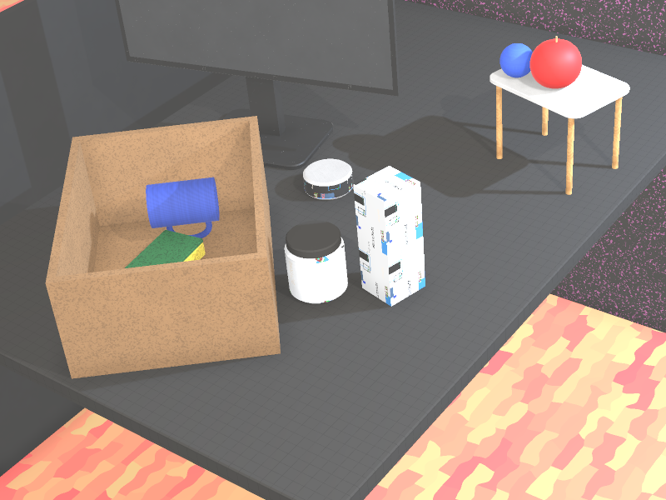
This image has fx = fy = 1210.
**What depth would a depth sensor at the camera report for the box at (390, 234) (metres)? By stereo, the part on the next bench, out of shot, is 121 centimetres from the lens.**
roughly 1.73 m

